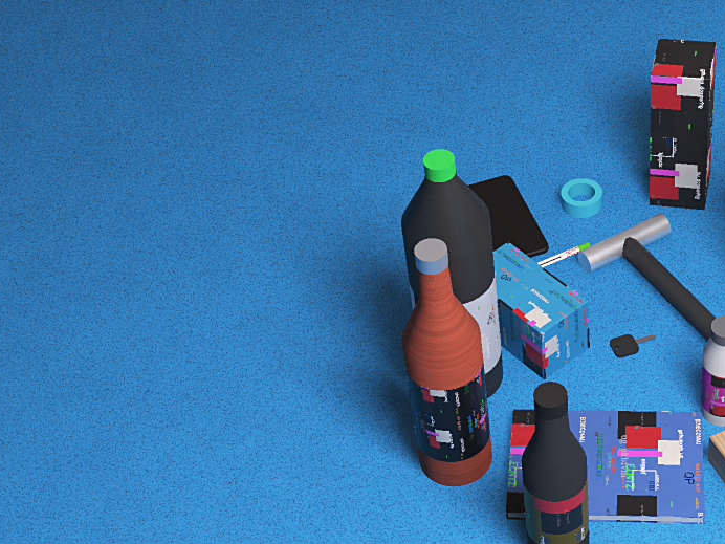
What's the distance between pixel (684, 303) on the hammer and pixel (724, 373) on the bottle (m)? 0.17 m
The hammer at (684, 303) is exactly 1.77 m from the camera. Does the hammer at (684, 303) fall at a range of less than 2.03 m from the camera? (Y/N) Y
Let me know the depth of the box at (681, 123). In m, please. 1.82 m
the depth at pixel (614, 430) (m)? 1.67 m
